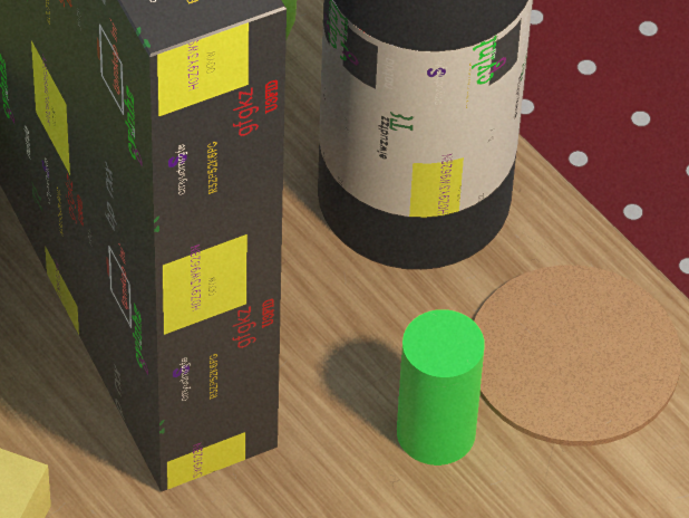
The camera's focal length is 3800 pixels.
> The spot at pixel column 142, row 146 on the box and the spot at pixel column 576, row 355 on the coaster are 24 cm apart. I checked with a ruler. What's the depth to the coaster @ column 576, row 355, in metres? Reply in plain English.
The coaster @ column 576, row 355 has a depth from the camera of 1.33 metres.
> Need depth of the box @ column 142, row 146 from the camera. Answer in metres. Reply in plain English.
In camera coordinates, the box @ column 142, row 146 has a depth of 1.15 metres.
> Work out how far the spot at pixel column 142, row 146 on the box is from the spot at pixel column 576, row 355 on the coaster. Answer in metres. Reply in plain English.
Straight-line distance, the spot at pixel column 142, row 146 on the box to the spot at pixel column 576, row 355 on the coaster: 0.24 metres.
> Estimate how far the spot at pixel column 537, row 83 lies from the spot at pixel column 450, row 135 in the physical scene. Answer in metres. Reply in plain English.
The distance from the spot at pixel column 450, row 135 to the spot at pixel column 537, row 83 is 0.79 metres.
